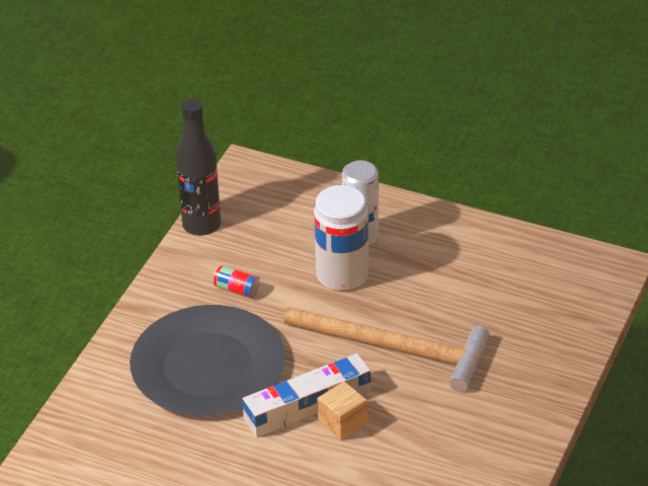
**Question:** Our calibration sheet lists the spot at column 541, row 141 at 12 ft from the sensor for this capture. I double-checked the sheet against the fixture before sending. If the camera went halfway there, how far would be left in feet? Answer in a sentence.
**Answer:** That comes to 6 ft.

